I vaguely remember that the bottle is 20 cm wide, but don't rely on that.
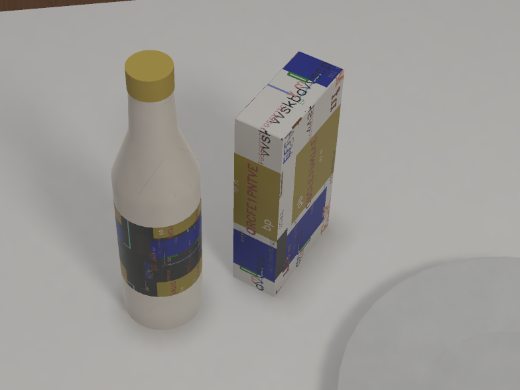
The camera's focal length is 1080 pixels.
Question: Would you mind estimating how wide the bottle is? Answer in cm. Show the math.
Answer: Distance ≈ 72.2 cm
Edges: (113, 191), (200, 187)
Apparent size = √((200 − 113)² + (191 − 187)²) = 87 px
Physical size = distance × apparent size ÷ focal length = 72.2 × 87 ÷ 1080 = 5.8 cm
